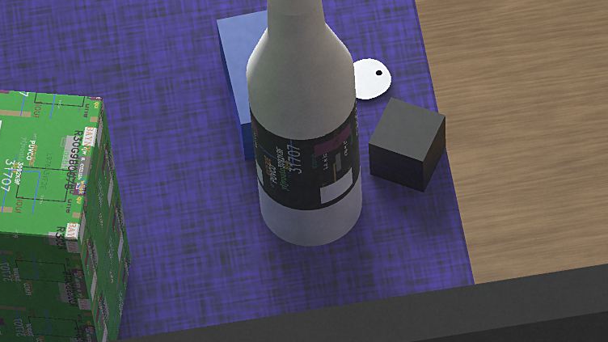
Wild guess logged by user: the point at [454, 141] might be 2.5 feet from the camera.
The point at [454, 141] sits 10.2 feet from the camera.
